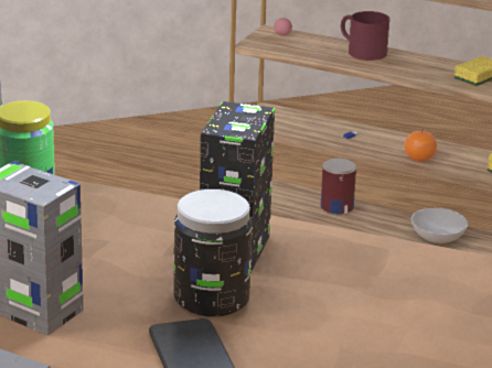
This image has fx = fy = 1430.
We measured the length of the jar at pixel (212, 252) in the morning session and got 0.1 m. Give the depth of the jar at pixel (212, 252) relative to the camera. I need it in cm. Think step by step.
Physical span = 10.0 cm (as stated)
Edges: (211, 316), (214, 190)
Span in pixels = sqrt((214 - 211)^2 + (316 - 190)^2) = 126 px
Depth = focal length * physical span / span in pixels = 1430 * 10.0 / 126 = 113.5 cm
